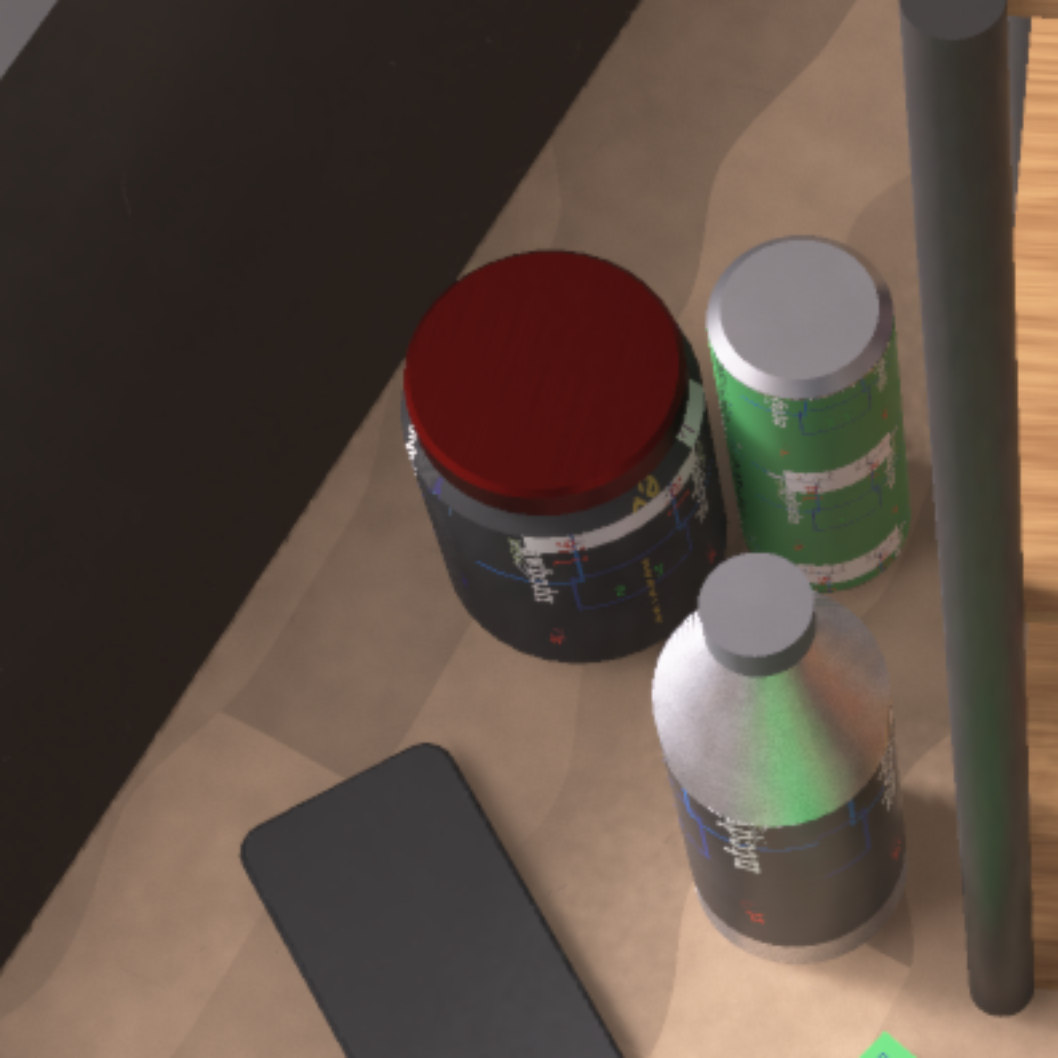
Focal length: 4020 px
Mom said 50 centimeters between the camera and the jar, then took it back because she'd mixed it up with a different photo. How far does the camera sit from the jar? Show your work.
True size ≈ 8.4 cm
Opposite edges: (426, 500), (707, 412)
Size in the image = √((707 − 426)² + (500 − 412)²) = 294 px
Distance = focal length × true size ÷ size in the image = 4020 × 8.4 ÷ 294 = 114.9 cm
